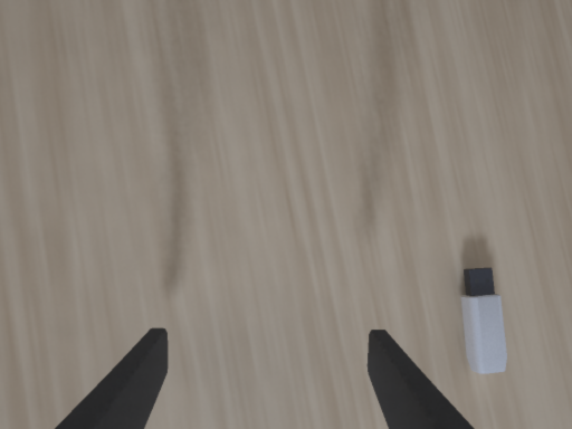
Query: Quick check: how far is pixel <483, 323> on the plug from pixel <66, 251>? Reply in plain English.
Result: Roughly 17.7 cm.
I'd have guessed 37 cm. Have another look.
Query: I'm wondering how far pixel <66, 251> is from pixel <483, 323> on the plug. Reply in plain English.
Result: Roughly 17.7 cm in a straight line.
